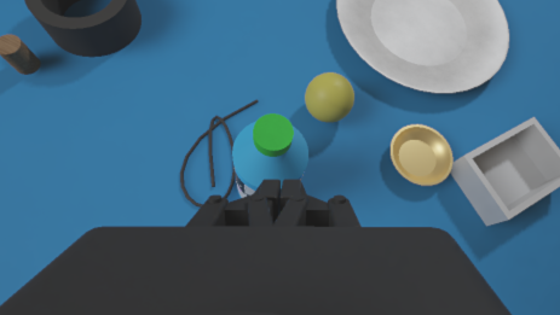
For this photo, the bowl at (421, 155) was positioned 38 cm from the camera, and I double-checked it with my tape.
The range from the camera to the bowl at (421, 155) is 38 cm.
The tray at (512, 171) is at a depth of 38.1 cm.
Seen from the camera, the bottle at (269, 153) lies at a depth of 24.2 cm.
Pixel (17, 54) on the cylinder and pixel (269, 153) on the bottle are 28.8 cm apart.
